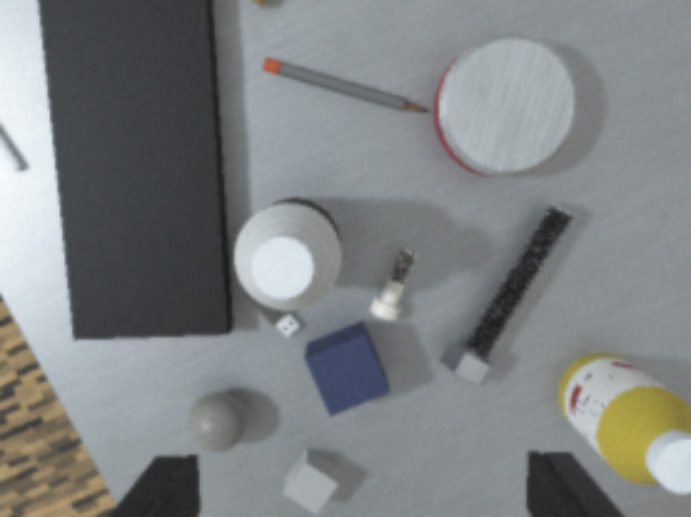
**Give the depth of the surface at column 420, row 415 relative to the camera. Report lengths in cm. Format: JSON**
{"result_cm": 51.7}

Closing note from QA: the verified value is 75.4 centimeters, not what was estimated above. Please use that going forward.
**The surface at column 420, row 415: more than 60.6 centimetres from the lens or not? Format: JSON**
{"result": true}

